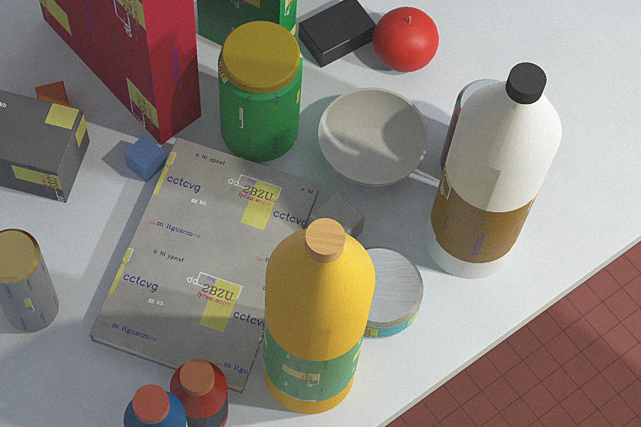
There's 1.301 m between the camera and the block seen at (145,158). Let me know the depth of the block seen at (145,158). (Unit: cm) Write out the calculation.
Depth ≈ 130.1 cm (your figure)
Answer: 130.1 cm
